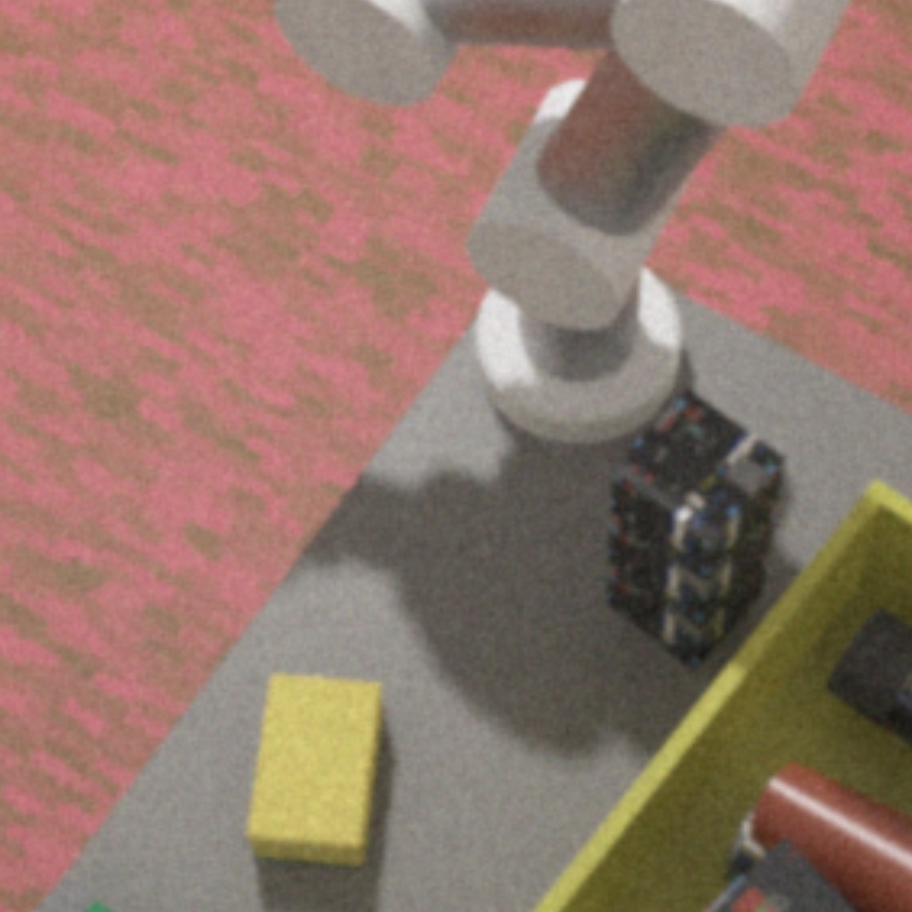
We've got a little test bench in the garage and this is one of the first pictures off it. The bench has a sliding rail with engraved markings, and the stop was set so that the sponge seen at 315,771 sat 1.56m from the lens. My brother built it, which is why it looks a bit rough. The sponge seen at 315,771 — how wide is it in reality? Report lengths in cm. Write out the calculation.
Depth ≈ 156.0 cm (as stated)
Edges: (259, 764), (374, 778)
Span in the image = √((374 - 259)² + (778 - 764)²) = 116 px
Focal length ≈ 2550 px
Physical span = depth × span in the image / focal length = 156.0 × 116 / 2550 = 7.1 cm
